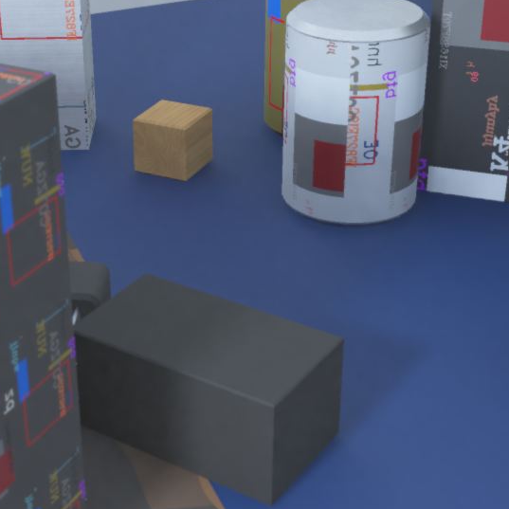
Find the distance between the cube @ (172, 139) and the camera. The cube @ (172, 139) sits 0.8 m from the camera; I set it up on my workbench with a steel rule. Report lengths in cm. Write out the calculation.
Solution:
Distance from the camera = 80.0 cm (given)
So the depth is 80.0 cm.
